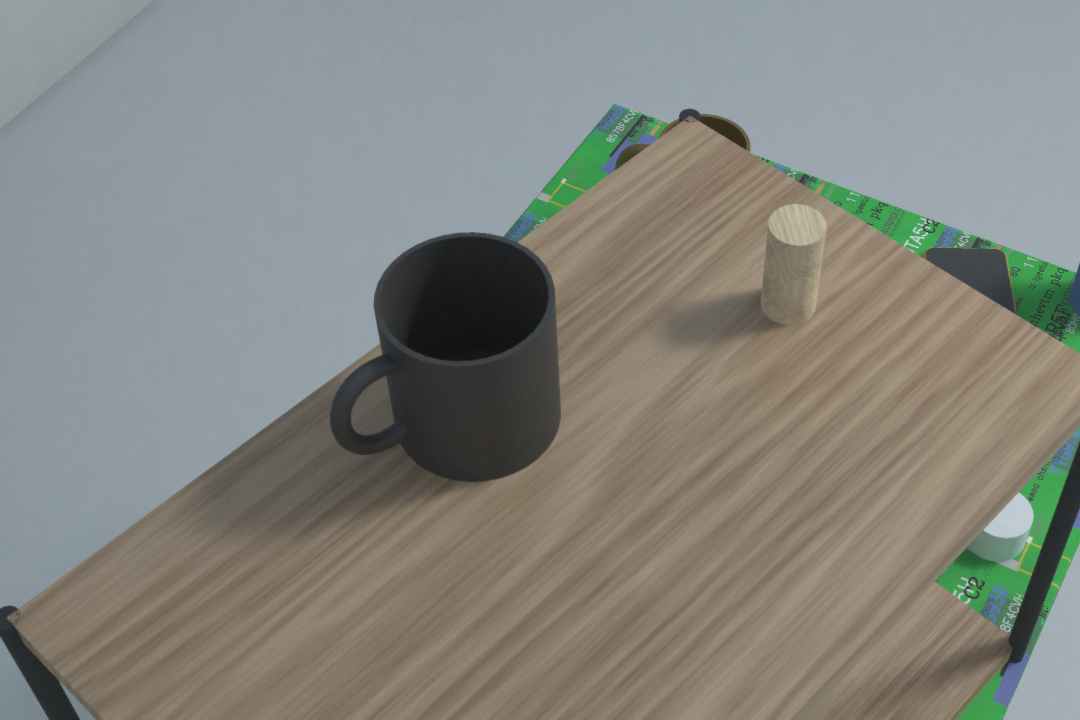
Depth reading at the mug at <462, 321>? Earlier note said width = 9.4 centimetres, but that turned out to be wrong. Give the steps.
Real size ≈ 9.3 cm
Edge pixels: (378, 331), (558, 380)
Size in pixels = √((558 - 378)² + (380 - 331)²) = 187 px
Focal length ≈ 1600 px
Depth = focal length × real size / size in pixels = 1600 × 9.3 / 187 = 79.6 cm
